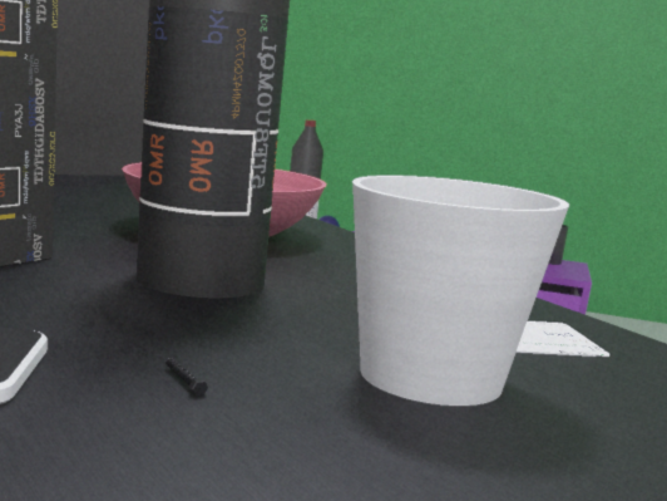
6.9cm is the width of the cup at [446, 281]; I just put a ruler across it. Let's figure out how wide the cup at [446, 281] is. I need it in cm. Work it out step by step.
Real size ≈ 6.9 cm (your figure)
Answer: 6.9 cm
